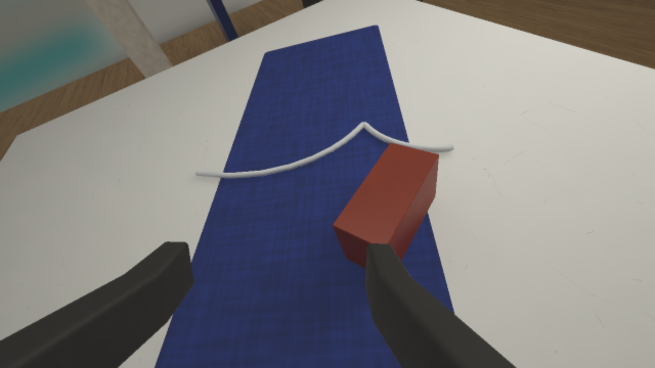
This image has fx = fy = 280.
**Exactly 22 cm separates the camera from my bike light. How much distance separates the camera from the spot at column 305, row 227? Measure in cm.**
26.6 centimeters

